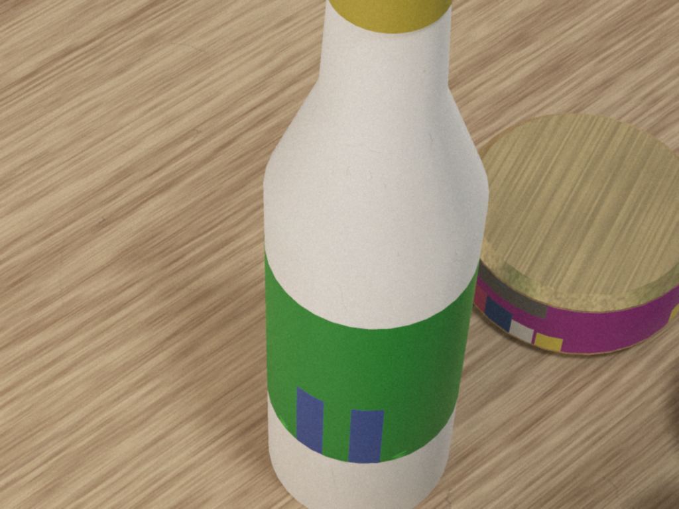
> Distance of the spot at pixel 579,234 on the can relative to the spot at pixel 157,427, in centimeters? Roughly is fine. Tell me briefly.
About 16 cm, straight-line.
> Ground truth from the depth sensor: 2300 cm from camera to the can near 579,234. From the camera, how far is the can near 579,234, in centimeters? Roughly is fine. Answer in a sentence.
Roughly 57 cm. The 2300 cm figure must have the wrong number or unit.
